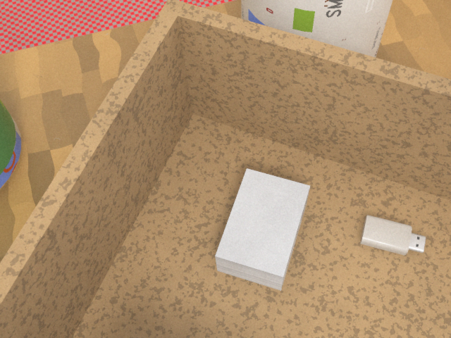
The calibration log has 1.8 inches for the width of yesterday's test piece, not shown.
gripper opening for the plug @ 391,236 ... 0.5 inches
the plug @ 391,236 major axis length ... 1.1 inches
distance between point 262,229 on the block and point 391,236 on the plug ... 2.3 inches
